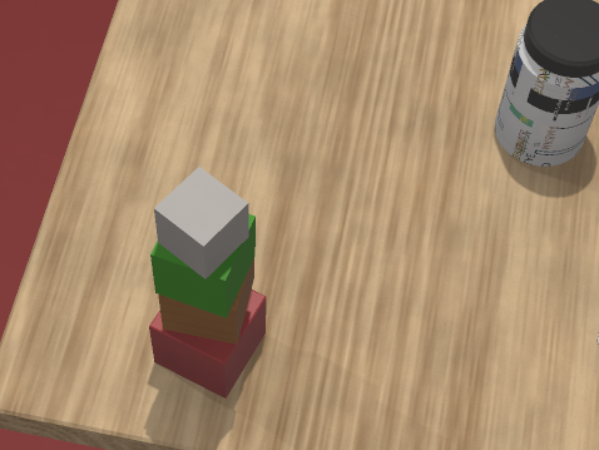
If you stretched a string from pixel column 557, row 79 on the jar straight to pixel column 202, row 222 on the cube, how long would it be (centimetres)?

Roughly 26.8 cm.

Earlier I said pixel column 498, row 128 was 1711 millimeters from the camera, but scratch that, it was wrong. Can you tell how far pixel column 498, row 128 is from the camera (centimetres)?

Roughly 85 cm.

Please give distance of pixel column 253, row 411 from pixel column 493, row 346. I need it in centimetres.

Roughly 15.4 cm.

